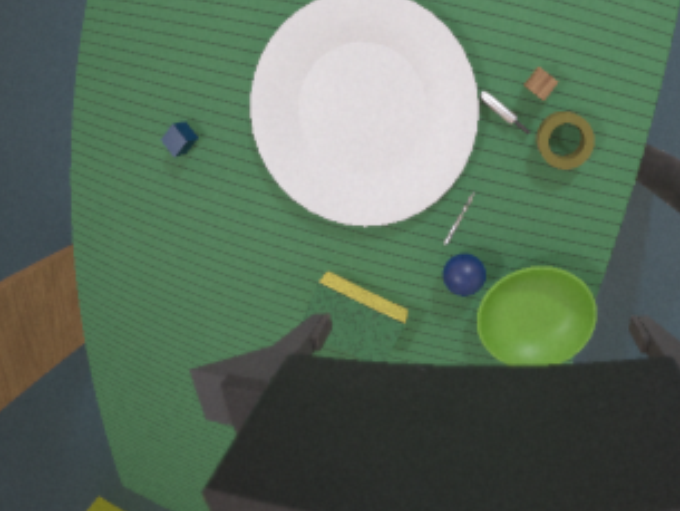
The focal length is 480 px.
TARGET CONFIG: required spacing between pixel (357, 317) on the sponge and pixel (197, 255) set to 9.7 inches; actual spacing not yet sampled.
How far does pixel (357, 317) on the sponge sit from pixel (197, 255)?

7.8 inches

